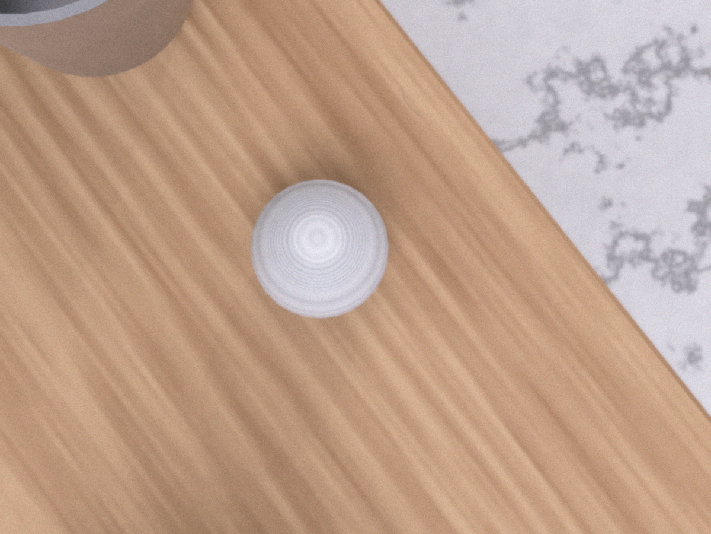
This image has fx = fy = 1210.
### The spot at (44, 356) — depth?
~36.4 cm.

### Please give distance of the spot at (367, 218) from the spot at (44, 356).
~10.9 cm.

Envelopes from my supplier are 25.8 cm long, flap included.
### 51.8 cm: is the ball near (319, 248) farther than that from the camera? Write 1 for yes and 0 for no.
0

